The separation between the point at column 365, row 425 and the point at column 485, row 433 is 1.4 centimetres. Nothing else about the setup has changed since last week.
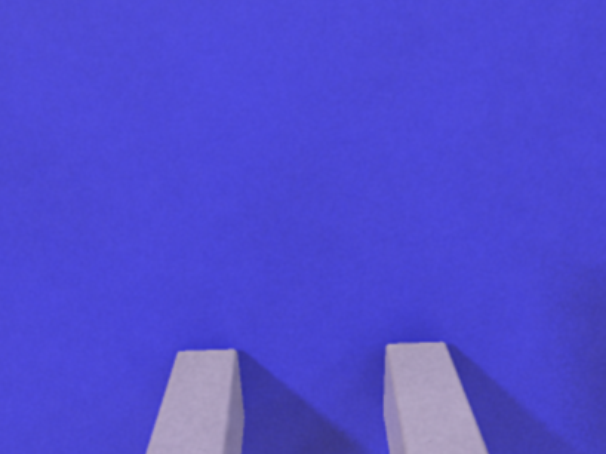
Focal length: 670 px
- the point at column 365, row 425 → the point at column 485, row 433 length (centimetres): 1.4
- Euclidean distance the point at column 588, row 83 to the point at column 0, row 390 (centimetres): 6.4
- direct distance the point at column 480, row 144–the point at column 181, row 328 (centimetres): 3.4
